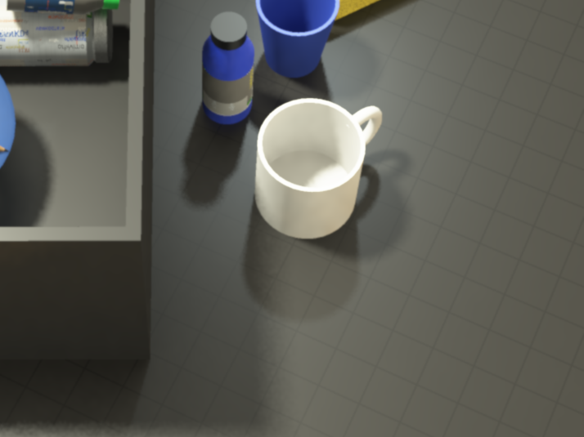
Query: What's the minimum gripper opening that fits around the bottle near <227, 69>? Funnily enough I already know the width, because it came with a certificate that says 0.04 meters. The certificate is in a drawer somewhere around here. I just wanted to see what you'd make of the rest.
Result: 0.04 meters wide.
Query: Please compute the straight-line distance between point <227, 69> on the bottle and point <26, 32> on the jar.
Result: Straight line: 0.17 meters.
